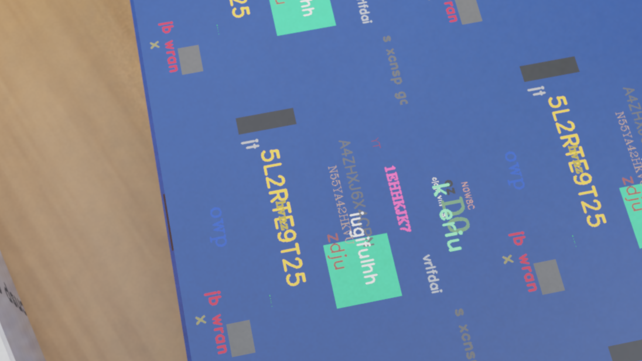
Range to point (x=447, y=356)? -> Maybe 17.2 cm.
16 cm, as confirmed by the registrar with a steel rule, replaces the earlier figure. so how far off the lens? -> That's 16 cm.
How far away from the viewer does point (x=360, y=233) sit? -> That's 16.7 cm.
